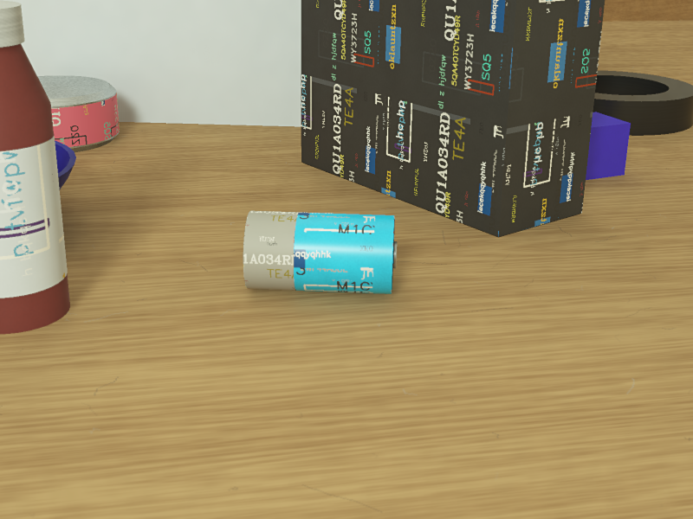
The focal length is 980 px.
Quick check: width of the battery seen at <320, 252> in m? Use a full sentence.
The width of the battery seen at <320, 252> is 0.032 metres.
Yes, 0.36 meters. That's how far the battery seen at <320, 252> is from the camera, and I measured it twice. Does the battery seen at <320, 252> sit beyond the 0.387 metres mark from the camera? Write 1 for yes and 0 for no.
0
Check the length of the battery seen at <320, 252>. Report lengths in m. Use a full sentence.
The span of the battery seen at <320, 252> along its longest direction is 0.056 metres.
